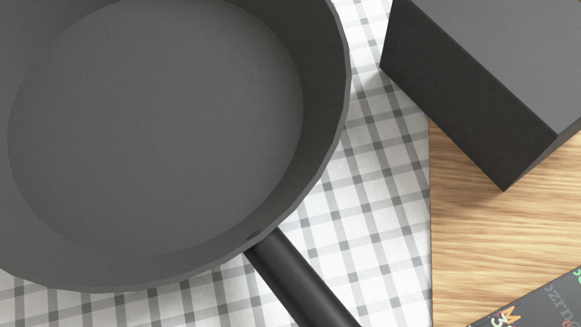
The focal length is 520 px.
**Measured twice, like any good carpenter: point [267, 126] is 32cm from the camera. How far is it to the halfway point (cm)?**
16cm

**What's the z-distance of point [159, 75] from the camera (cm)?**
around 33.8cm

